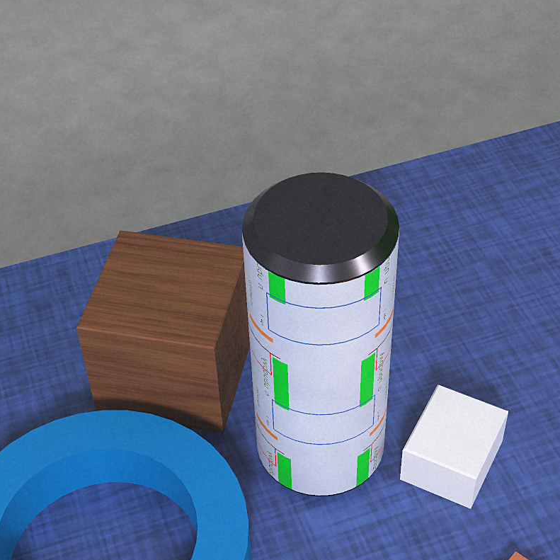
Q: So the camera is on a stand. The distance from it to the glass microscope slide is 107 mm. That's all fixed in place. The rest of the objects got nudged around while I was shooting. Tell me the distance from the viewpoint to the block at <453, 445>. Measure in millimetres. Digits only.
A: 444
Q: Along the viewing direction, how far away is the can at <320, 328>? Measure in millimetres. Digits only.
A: 376
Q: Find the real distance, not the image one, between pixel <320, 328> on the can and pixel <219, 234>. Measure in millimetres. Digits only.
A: 195
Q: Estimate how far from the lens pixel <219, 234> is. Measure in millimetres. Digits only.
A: 562
